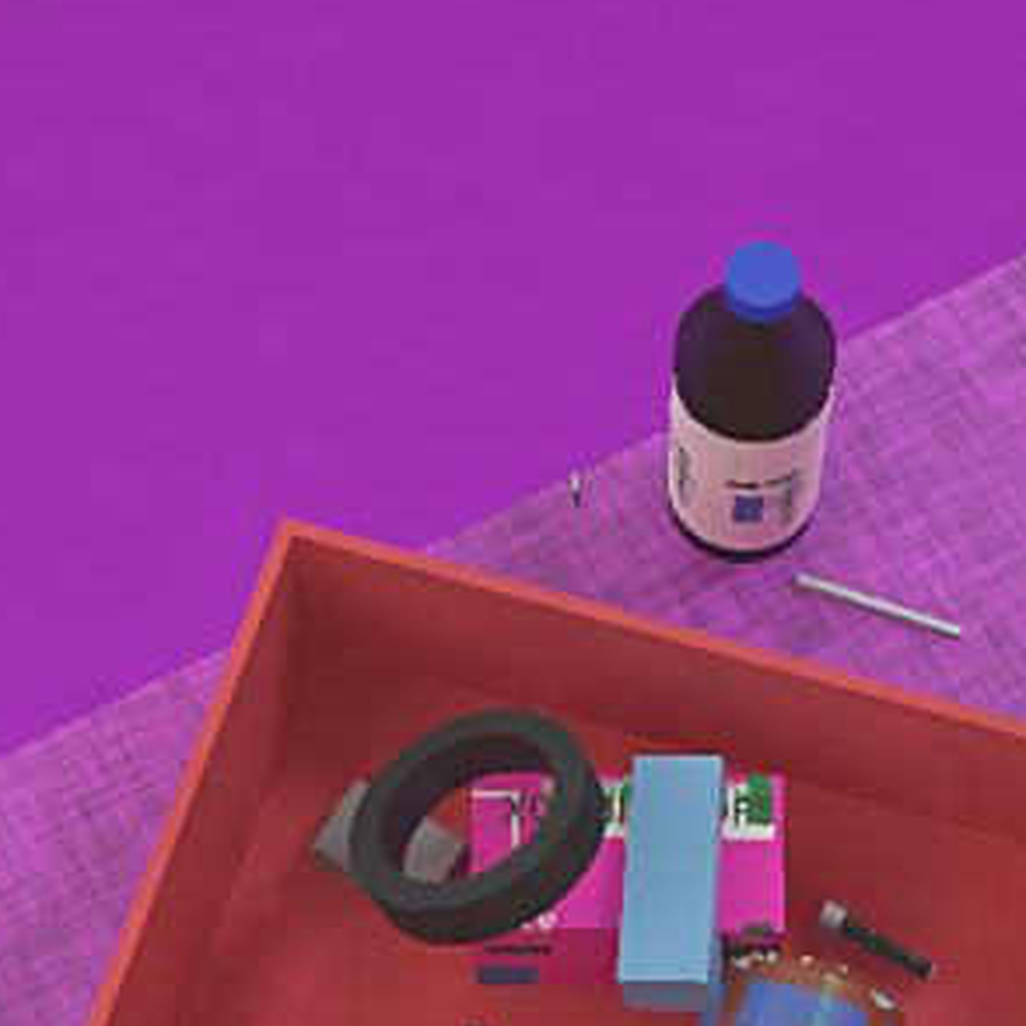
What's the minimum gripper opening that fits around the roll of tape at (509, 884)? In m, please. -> 0.1
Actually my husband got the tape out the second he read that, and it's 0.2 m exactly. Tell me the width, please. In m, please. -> 0.2
